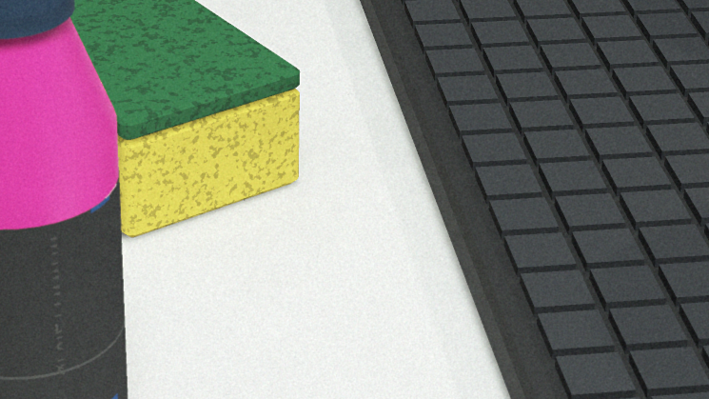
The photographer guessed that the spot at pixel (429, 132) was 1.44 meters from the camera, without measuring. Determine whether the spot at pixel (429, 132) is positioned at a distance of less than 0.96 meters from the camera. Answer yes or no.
yes

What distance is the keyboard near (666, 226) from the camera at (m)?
0.55 meters

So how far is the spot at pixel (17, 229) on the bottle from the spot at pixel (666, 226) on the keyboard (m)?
0.2 meters

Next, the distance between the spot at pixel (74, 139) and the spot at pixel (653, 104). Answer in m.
0.24 meters

